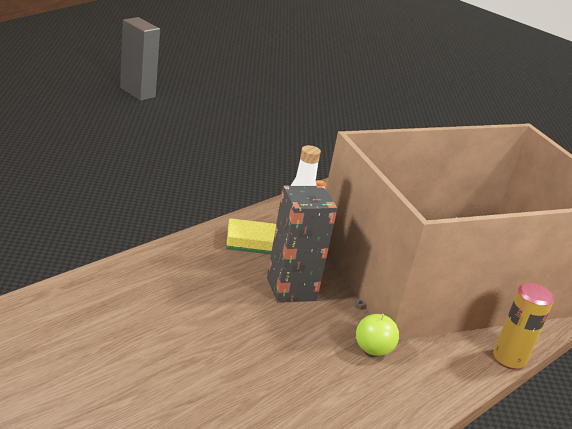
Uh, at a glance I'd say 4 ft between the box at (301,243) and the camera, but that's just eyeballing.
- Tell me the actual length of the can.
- 0.5 ft
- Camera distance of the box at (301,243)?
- 4.2 ft
